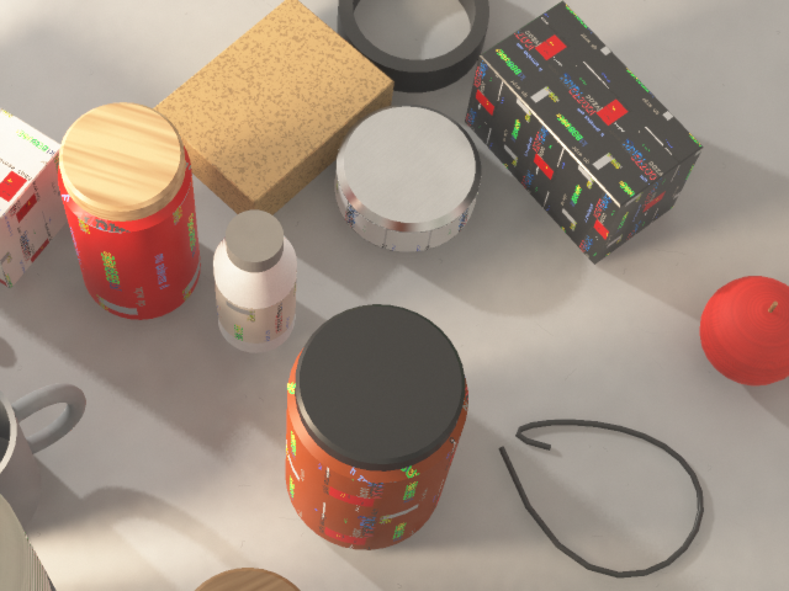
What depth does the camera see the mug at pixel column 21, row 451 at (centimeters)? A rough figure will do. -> 80 centimeters
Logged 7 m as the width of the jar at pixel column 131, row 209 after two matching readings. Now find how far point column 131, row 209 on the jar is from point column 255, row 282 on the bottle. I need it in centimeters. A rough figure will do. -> 8 centimeters
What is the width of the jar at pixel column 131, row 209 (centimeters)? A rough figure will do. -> That 7 m doesn't fit this picture. I'd estimate 7 centimeters.
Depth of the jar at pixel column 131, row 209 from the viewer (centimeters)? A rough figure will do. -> 78 centimeters
